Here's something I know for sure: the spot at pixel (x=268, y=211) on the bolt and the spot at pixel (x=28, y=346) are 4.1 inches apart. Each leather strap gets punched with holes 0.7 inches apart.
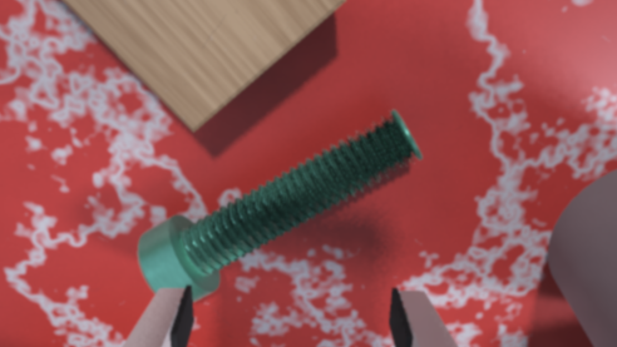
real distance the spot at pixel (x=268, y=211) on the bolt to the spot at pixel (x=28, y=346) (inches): 4.1
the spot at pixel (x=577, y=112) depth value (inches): 6.1
